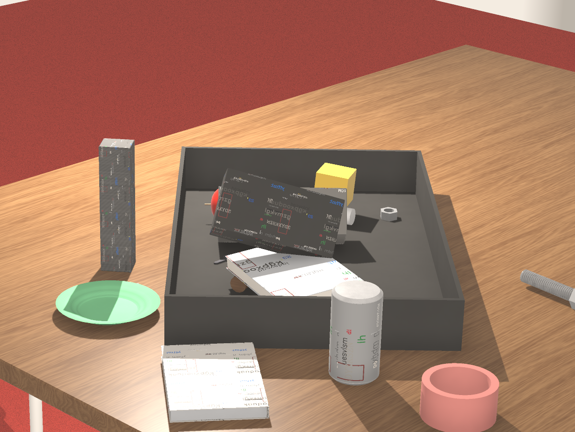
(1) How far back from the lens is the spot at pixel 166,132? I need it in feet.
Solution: 19.1
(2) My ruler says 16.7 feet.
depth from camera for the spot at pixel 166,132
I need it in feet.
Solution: 16.7
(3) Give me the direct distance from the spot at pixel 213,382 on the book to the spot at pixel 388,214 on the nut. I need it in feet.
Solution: 1.9
